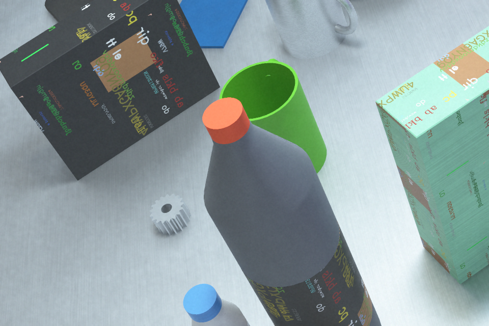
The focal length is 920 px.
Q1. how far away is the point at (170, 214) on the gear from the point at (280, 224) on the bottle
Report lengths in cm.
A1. 35 centimetres

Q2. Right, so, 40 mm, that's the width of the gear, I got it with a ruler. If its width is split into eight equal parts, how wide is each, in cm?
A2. 0.5 centimetres

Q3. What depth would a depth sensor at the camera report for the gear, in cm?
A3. 101.5 centimetres

